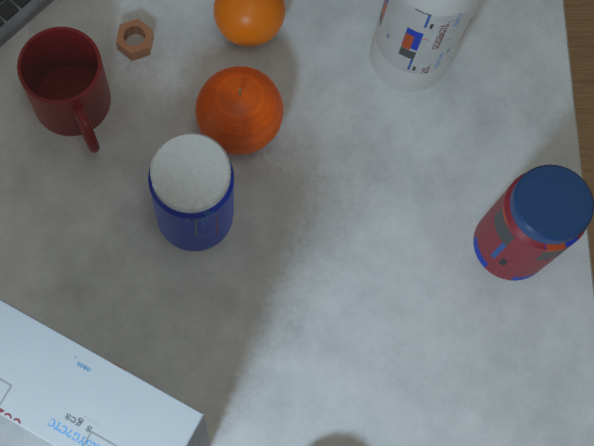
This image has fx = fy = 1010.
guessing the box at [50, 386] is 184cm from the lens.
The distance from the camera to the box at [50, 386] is 59cm.
